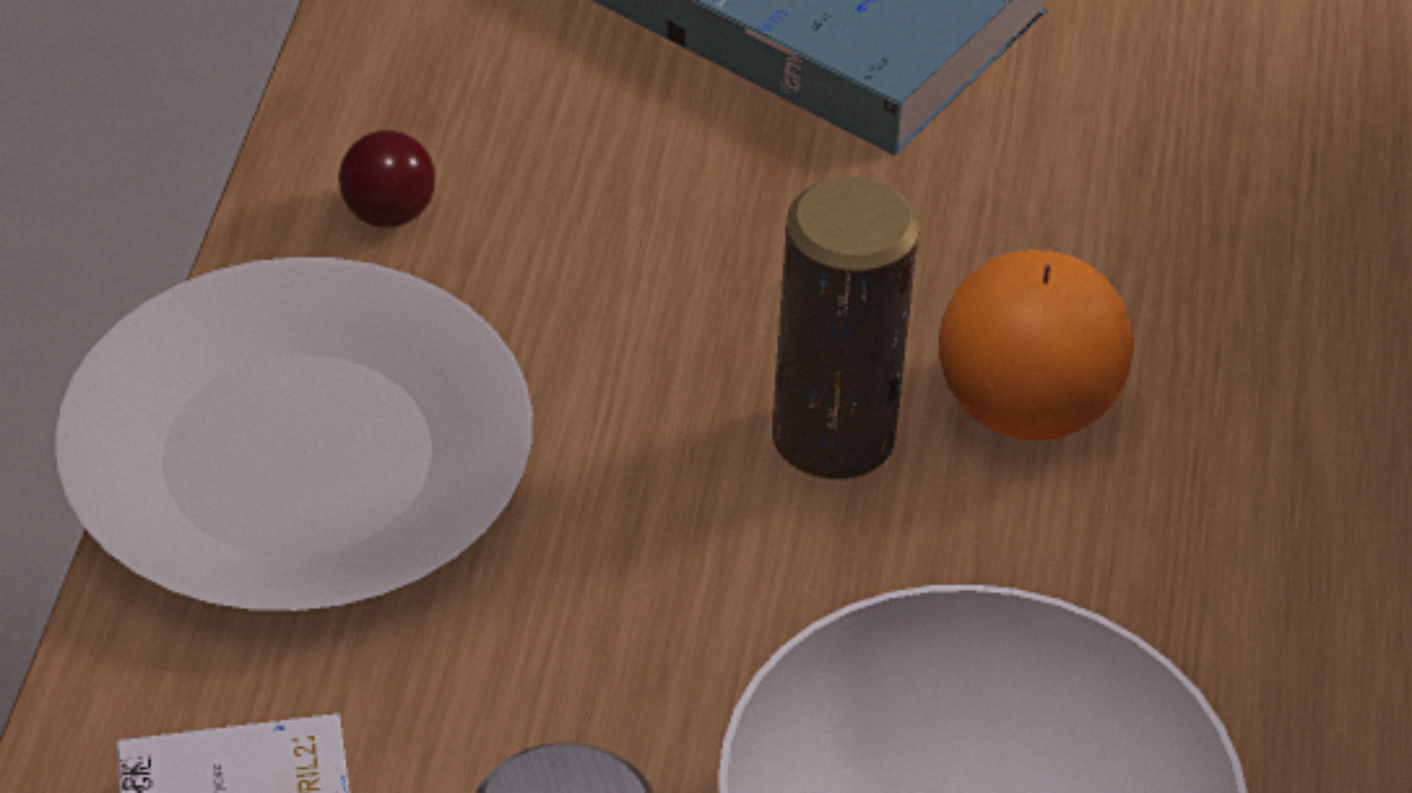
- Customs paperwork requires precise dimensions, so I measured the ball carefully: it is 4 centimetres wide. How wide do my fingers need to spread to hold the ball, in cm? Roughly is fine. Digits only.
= 4
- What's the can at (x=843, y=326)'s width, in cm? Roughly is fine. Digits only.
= 5
